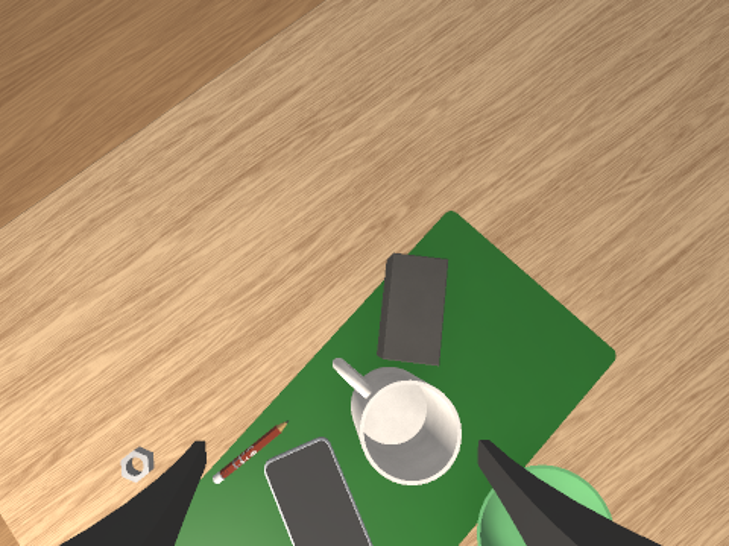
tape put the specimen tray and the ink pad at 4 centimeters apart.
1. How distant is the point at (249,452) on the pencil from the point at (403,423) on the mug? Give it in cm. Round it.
about 15 centimeters
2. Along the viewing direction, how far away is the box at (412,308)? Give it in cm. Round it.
about 39 centimeters
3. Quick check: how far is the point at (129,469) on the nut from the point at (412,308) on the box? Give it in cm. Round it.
about 31 centimeters
